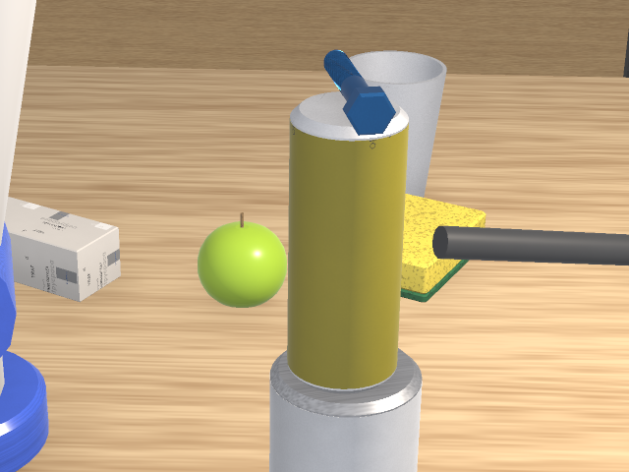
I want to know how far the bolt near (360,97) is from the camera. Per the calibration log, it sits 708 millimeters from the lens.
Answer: 708 millimeters
